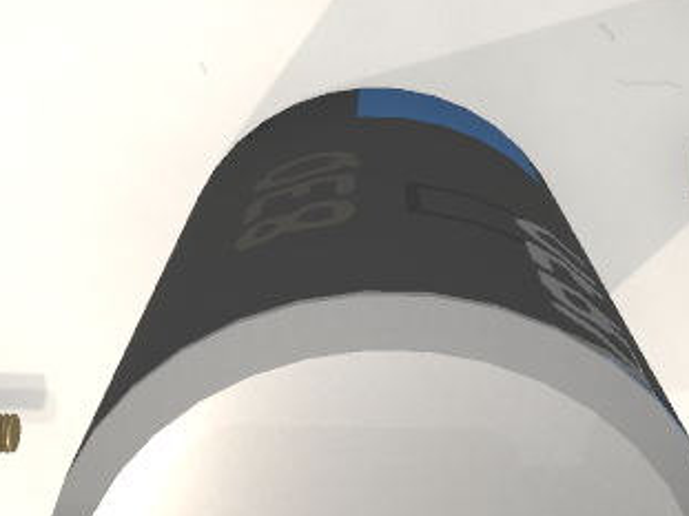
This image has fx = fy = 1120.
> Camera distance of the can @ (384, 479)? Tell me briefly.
It's about 0.111 m away.
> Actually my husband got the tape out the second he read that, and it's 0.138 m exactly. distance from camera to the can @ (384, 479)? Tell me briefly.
It's 0.138 m, as stated.
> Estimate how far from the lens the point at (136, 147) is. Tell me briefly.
Depth: 0.266 m.
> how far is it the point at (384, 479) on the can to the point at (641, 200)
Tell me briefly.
Straight line: 0.152 m.
